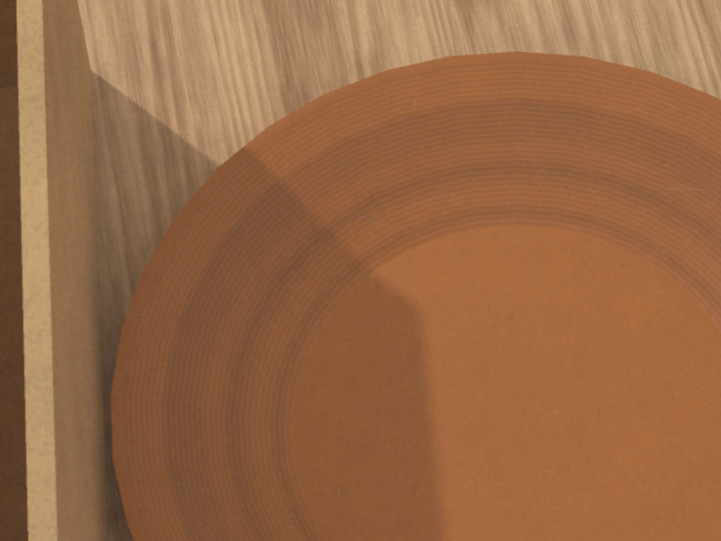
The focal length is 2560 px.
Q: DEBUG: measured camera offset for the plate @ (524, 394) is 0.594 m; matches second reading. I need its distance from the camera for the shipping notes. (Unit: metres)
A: 0.594 m
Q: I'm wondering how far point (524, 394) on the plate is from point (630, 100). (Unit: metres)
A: approximately 0.078 m
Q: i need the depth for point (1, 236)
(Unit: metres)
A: approximately 0.618 m
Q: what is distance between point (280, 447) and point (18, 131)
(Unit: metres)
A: approximately 0.109 m
